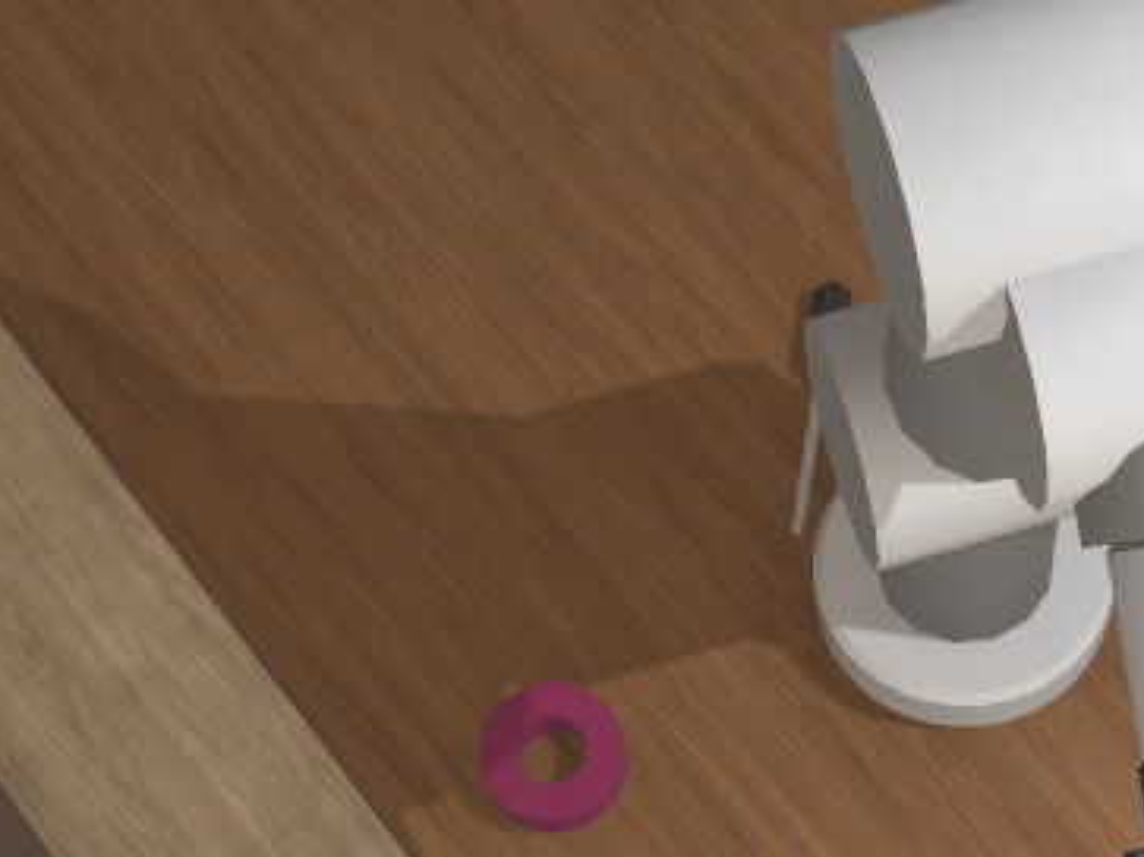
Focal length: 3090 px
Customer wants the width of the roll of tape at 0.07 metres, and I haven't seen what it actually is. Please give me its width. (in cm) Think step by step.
Depth ~ 137.2 cm
Edges: (480, 757), (625, 757)
Size in the image = 625 - 480 = 145 px
Real size = depth * size in the image / focal length = 137.2 * 145 / 3090 = 6.4 cm
